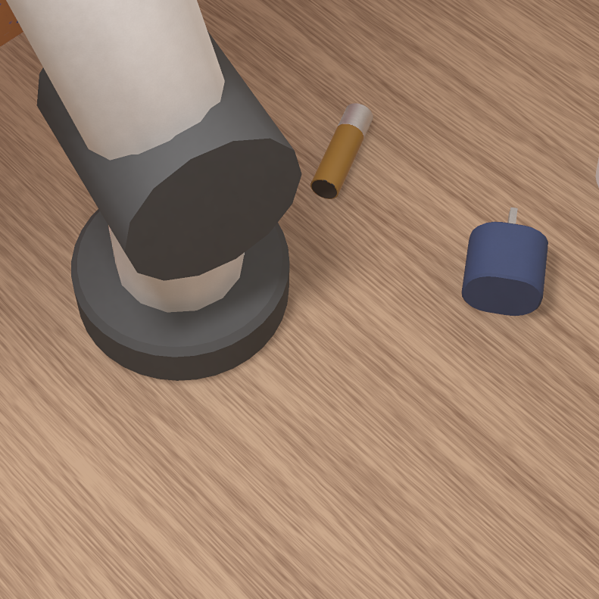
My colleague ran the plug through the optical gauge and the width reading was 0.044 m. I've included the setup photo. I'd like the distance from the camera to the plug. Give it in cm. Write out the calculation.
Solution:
Real size = 4.4 cm, as given
Edge pixels: (466, 255), (545, 266)
Size in the image = √((545 - 466)² + (266 - 255)²) = 80 px
Focal length ≈ 1240 px
Distance = focal length · real size / size in the image = 1240 · 4.4 / 80 = 68.2 cm
